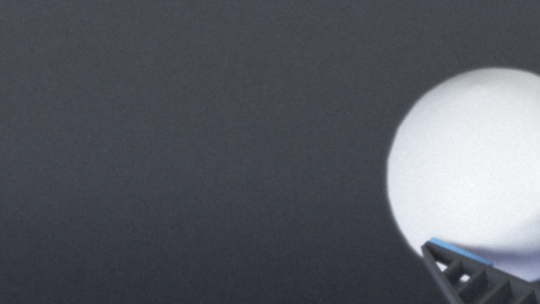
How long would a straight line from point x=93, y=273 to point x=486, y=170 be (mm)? 762 mm
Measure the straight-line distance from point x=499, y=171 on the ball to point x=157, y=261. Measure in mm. Estimated: 728 mm.
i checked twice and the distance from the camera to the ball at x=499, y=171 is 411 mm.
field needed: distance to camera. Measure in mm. 411 mm, as you mentioned.
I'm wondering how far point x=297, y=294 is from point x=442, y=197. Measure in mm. I get 760 mm.
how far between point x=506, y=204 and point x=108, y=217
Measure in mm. I get 664 mm.
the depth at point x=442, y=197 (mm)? The camera is 418 mm from point x=442, y=197.
